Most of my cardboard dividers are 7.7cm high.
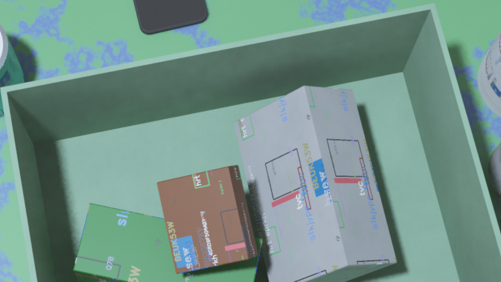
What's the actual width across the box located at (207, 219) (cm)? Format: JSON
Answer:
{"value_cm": 7.1}
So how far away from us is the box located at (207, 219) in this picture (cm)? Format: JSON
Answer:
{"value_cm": 104.1}
